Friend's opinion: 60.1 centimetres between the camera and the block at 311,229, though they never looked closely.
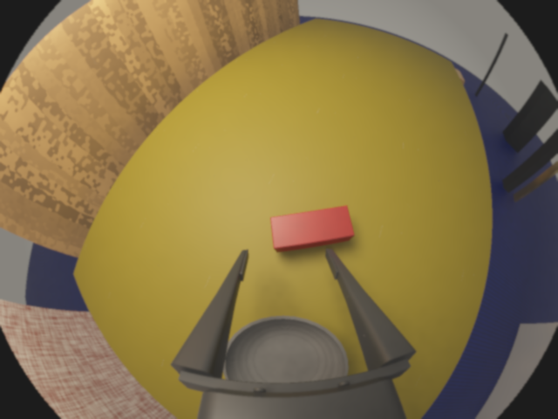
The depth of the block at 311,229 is 18.8 centimetres.
